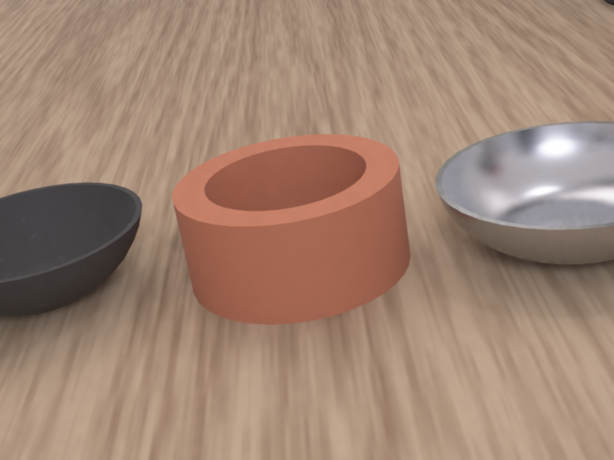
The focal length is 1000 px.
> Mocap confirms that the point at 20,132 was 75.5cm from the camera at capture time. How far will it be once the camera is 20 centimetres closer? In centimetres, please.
55.5 centimetres
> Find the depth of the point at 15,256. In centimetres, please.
52.6 centimetres
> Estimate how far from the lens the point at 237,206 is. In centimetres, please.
49.6 centimetres
